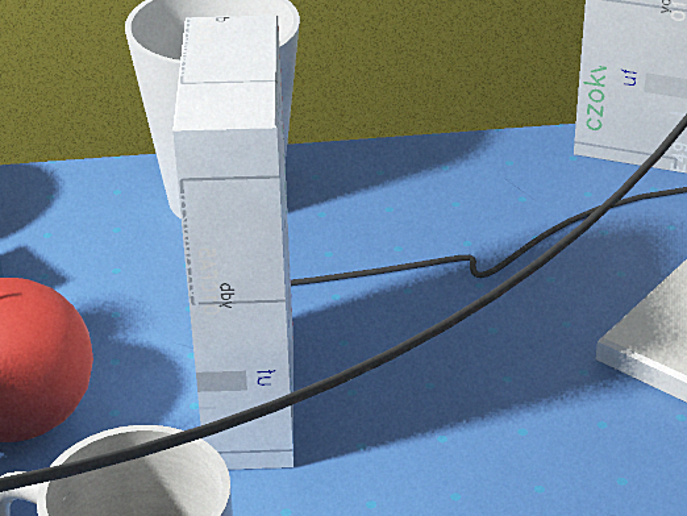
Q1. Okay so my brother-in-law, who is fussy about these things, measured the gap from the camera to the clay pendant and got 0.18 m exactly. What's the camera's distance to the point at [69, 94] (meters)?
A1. 1.21 m

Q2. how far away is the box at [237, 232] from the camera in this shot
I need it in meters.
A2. 0.62 m

